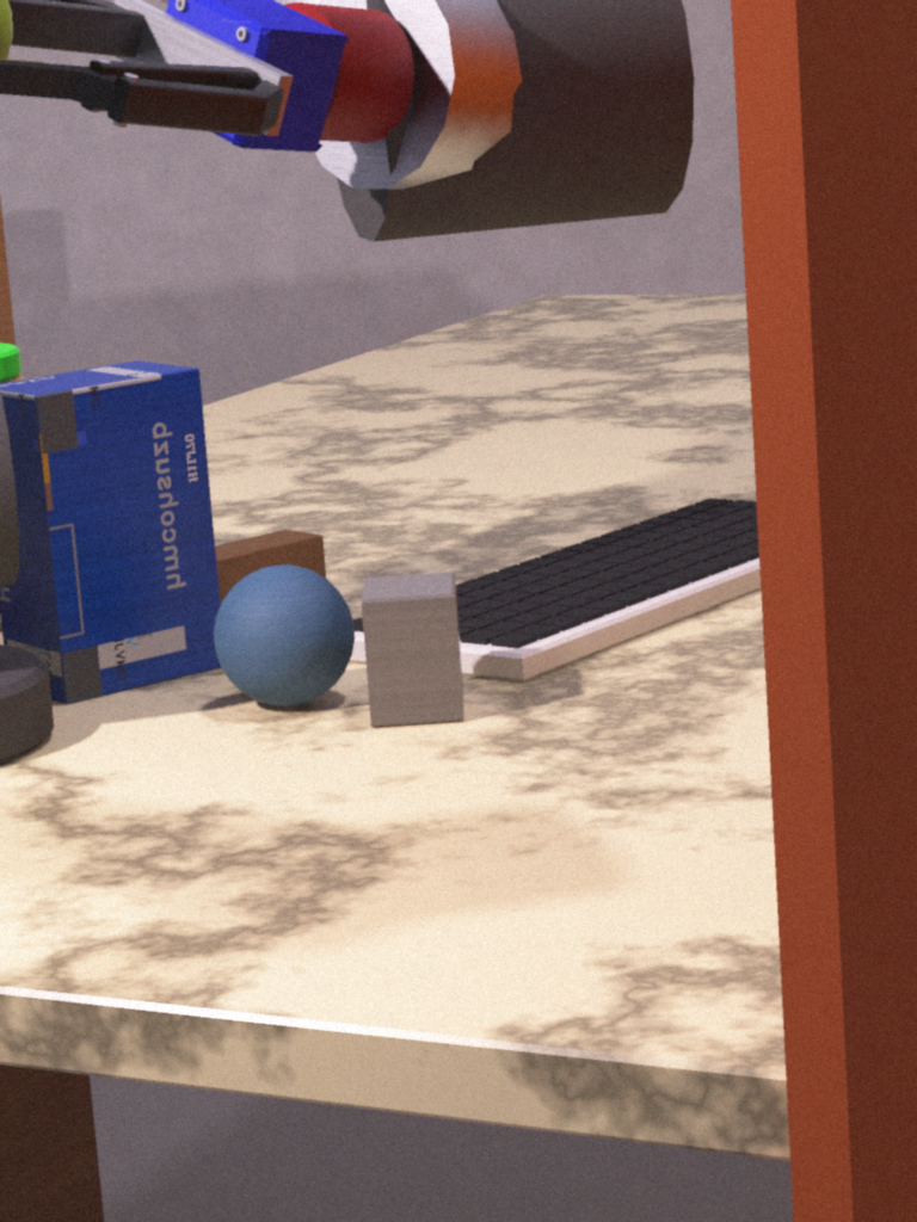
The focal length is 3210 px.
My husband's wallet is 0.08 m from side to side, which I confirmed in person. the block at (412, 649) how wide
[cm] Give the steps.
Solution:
Depth ≈ 146.2 cm
Edges: (366, 653), (459, 646)
Span in pixels = √((459 - 366)² + (653 - 646)²) = 93 px
Real span = depth · span in pixels / focal length = 146.2 · 93 / 3210 = 4.2 cm
